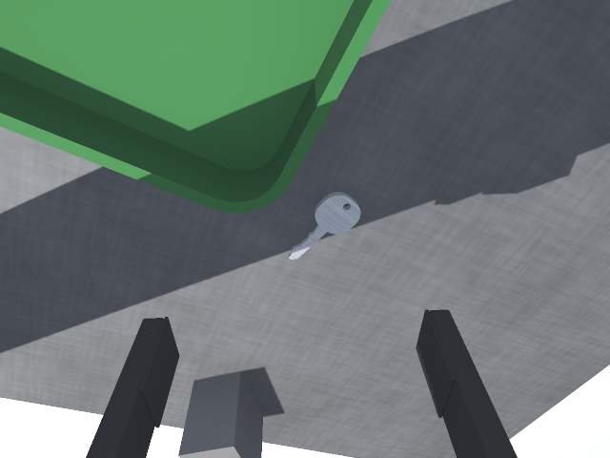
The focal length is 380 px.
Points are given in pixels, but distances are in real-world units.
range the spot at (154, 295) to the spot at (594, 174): 0.25 meters
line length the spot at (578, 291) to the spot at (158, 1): 0.281 meters
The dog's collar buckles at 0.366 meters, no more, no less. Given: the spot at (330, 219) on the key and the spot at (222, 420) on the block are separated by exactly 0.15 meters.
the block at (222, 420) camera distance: 0.245 meters
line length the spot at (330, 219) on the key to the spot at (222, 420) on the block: 0.15 meters
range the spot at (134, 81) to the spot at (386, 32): 0.105 meters
